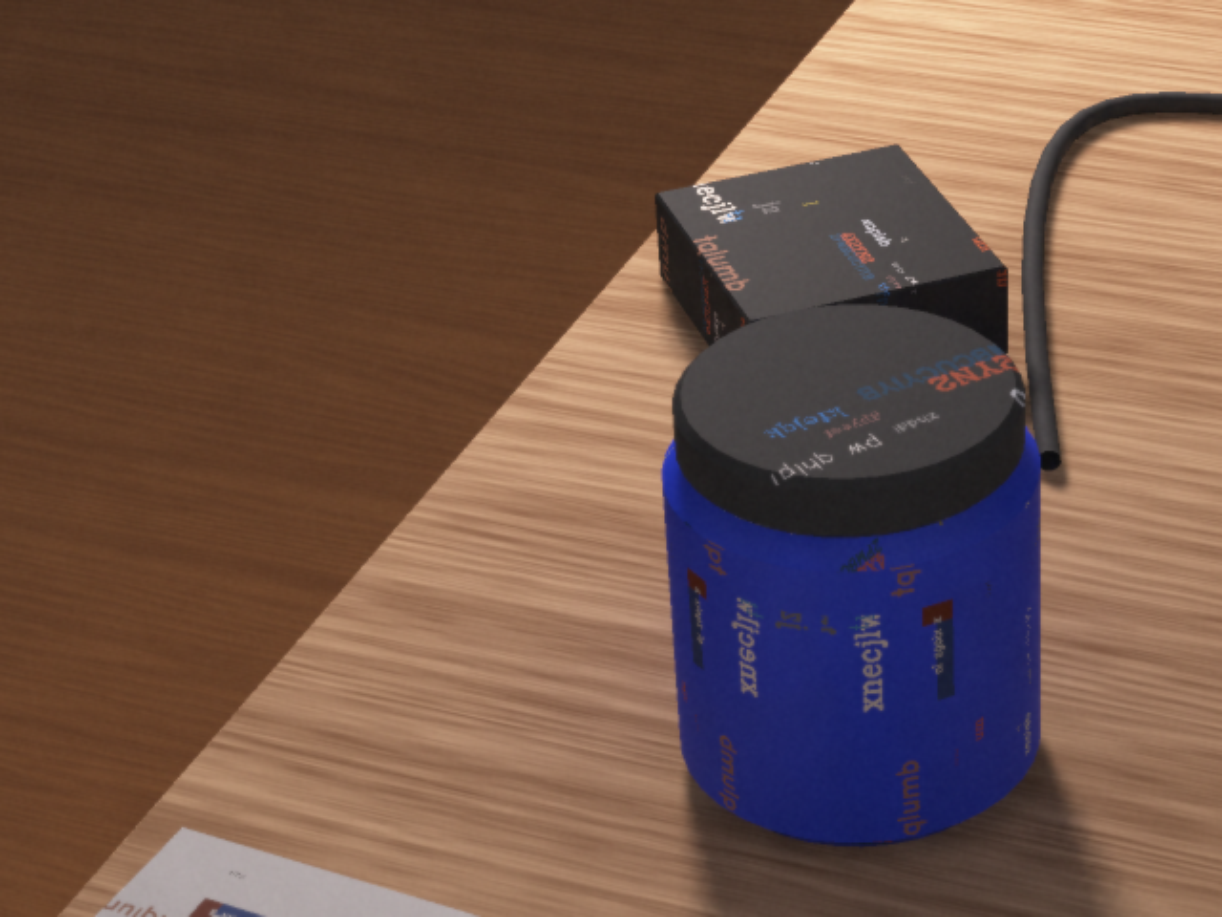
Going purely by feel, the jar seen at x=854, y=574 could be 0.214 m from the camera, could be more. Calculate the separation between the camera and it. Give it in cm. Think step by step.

True size ≈ 8.1 cm
Endpoints: (669, 575), (1039, 575)
Apparent size = 1039 - 669 = 370 px
Focal length ≈ 3420 px
Depth = focal length * true size / apparent size = 3420 * 8.1 / 370 = 74.9 cm
